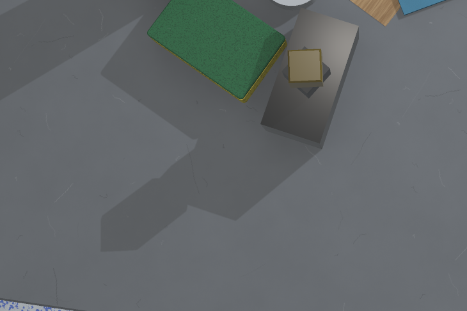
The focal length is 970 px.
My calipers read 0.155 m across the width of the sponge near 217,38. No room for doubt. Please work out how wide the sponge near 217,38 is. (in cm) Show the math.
Real size = 15.5 cm, as given
Answer: 15.5 cm
